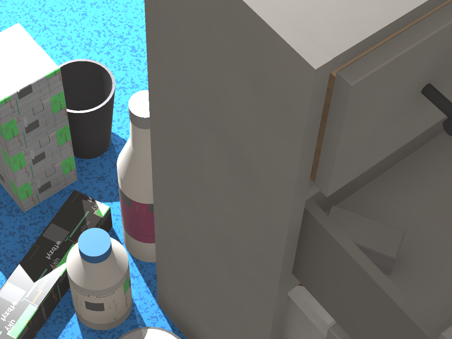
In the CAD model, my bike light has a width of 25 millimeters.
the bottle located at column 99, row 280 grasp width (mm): 57
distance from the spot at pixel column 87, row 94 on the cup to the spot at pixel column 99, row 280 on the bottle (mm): 259
